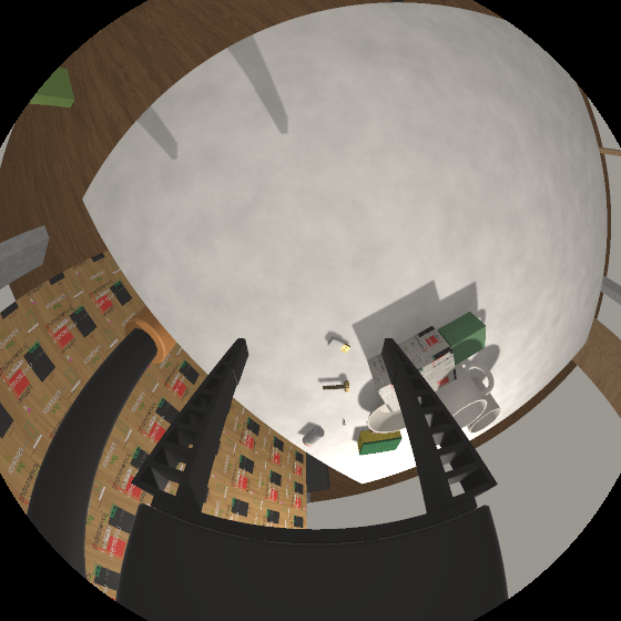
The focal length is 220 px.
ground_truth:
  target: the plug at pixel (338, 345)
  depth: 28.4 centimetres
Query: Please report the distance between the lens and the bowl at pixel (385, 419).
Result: 36.9 centimetres.
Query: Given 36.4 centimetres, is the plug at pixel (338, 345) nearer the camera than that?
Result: Yes.
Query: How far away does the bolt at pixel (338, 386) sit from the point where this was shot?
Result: 32 centimetres.
